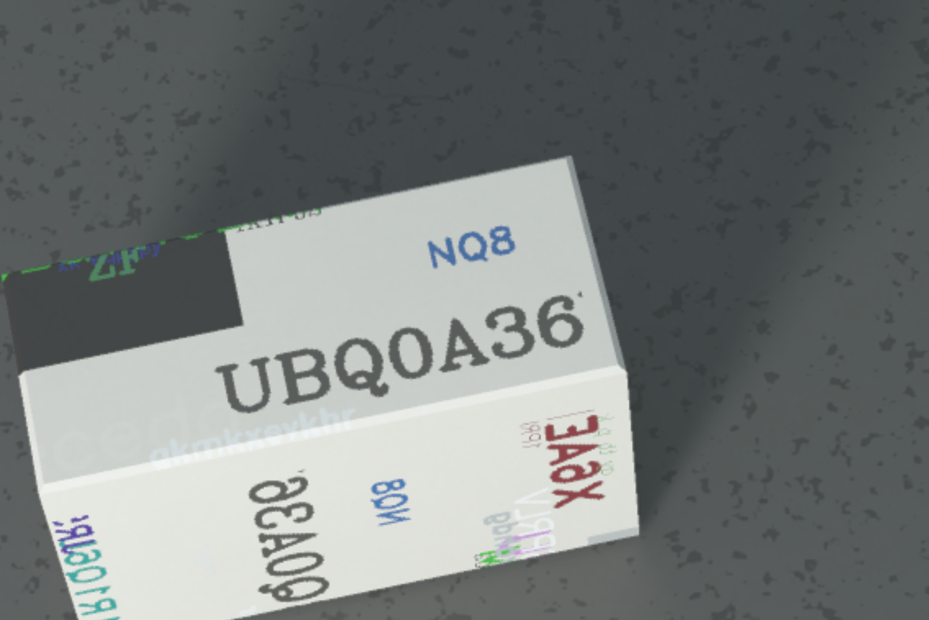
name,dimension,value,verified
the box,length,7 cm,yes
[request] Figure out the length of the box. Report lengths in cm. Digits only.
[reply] 7
